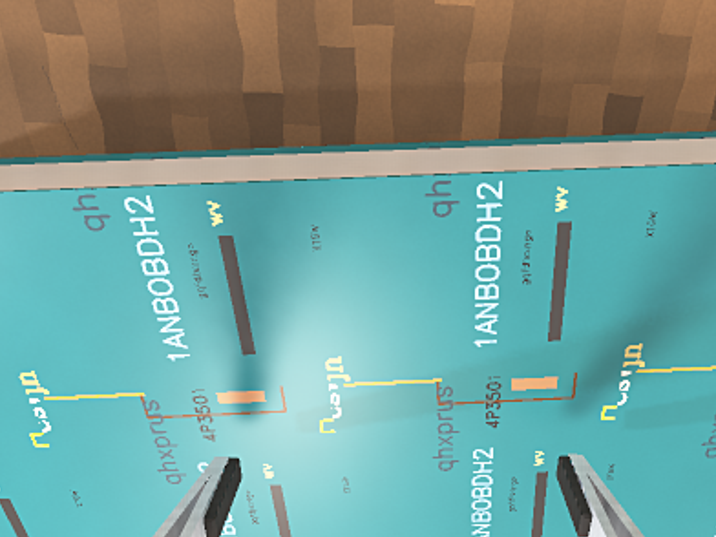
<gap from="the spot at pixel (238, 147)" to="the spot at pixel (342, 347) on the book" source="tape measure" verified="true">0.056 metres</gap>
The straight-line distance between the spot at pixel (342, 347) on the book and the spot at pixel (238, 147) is 0.056 metres.
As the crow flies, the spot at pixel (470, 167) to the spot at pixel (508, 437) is 0.066 metres.
